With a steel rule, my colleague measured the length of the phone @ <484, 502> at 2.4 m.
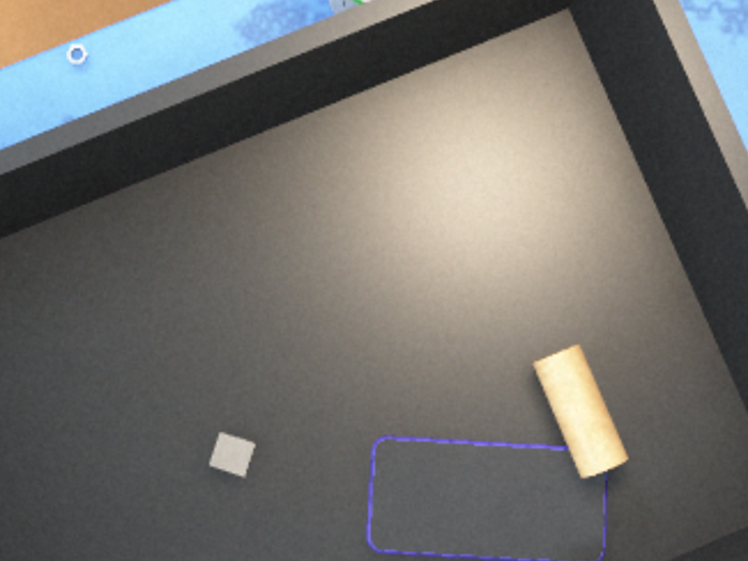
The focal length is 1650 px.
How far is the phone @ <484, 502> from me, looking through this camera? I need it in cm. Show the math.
2.4 m can't be right, so I'll go by the picture.
Real size ≈ 15.8 cm
Opposite edges: (369, 493), (605, 507)
Apparent size = √((605 - 369)² + (507 - 493)²) = 236 px
Depth = focal length · real size / apparent size = 1650 · 15.8 / 236 = 110.5 cm
